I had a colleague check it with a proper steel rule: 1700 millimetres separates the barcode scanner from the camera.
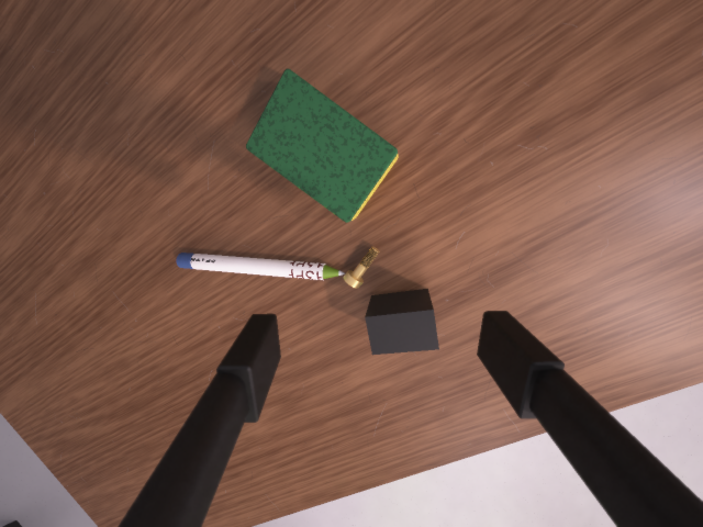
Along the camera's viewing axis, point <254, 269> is 232 millimetres out.
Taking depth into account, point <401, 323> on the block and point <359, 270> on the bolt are 53 millimetres apart.
